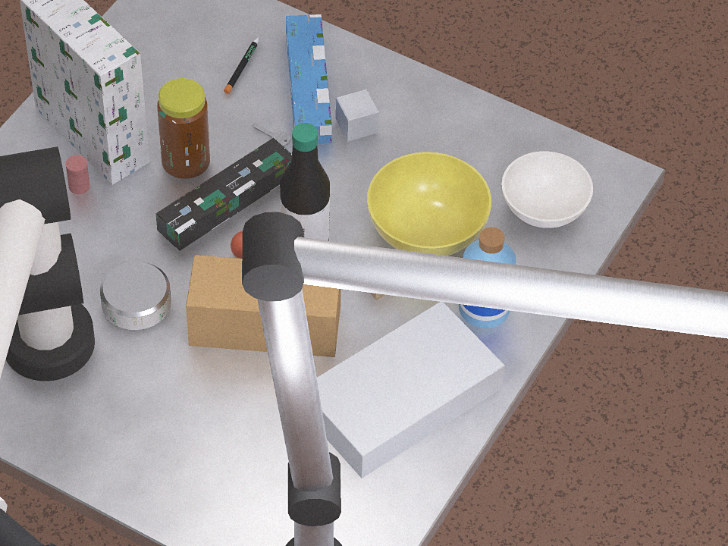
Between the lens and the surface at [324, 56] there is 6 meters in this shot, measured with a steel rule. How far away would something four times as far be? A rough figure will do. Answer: 24 meters
